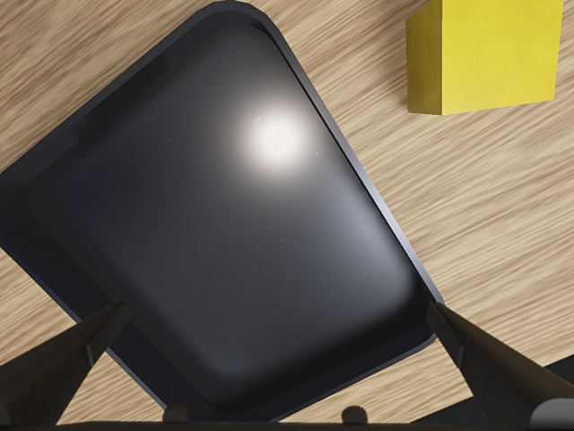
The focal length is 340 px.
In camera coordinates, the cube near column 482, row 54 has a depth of 179 millimetres.
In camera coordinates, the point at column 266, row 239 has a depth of 276 millimetres.
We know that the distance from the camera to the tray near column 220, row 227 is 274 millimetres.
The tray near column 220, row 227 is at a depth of 274 millimetres.
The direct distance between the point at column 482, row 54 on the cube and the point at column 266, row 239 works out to 186 millimetres.
